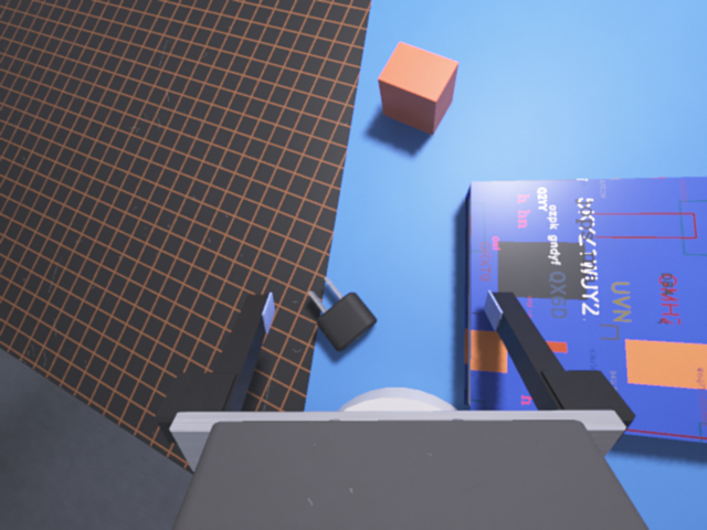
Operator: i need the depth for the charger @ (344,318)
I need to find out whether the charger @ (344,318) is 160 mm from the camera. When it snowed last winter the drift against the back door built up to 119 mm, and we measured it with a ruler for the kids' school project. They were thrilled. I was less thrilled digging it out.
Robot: about 182 mm
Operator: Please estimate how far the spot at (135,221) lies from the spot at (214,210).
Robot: about 65 mm
